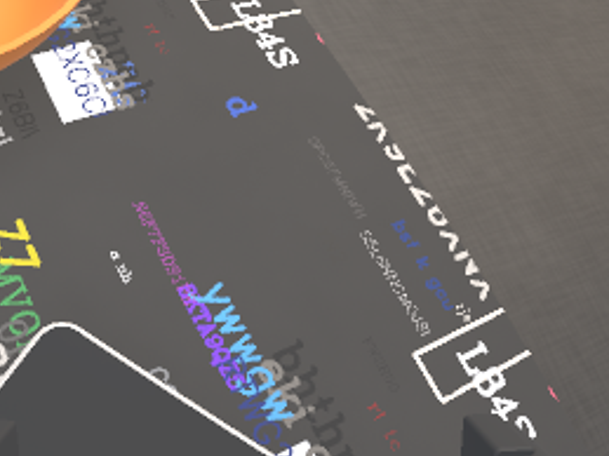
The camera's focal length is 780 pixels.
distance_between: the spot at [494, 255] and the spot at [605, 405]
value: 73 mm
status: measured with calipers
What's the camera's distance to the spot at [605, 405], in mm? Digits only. 280
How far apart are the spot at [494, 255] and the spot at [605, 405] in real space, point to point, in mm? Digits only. 73
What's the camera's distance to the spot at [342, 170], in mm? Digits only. 298
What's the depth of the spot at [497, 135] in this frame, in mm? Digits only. 335
